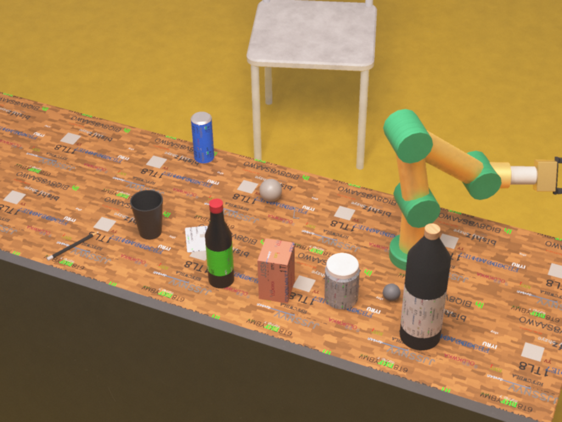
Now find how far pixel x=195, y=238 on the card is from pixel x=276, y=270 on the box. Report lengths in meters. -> 0.3 m
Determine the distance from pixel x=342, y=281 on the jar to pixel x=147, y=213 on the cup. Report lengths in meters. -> 0.5 m
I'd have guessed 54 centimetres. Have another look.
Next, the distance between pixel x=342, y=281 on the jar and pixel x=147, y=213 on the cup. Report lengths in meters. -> 0.5 m
